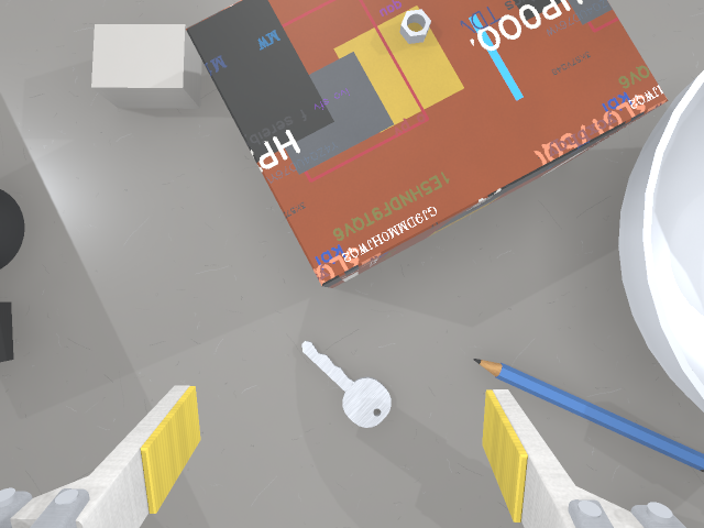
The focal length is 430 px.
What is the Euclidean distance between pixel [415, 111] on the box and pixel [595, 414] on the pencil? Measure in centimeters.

17.6

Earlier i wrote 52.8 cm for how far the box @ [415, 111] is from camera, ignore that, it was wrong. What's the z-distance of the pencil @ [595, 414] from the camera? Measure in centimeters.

21.7

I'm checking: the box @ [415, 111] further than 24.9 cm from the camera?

no

